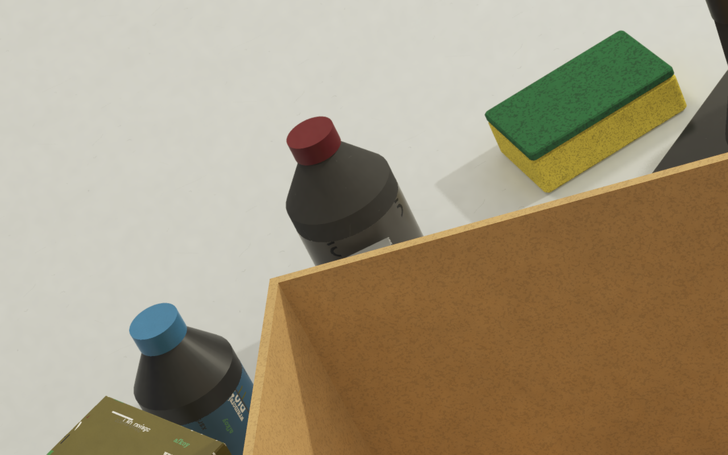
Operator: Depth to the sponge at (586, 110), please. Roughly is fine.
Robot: ~146 cm
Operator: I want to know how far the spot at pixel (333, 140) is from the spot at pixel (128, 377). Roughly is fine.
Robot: ~24 cm
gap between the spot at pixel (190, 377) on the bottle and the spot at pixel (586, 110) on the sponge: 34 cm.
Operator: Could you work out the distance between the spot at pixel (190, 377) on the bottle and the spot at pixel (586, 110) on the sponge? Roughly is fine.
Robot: 34 cm
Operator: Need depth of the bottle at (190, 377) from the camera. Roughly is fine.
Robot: ~130 cm
